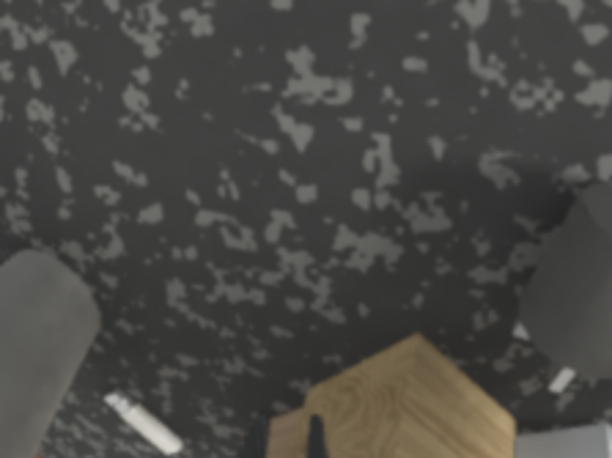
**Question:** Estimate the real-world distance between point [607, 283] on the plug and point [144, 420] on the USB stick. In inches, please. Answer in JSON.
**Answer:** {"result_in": 9.4}

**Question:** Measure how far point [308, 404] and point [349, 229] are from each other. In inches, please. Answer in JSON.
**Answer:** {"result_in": 3.3}

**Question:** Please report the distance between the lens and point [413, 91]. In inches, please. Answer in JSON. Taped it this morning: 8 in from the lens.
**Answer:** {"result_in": 8}

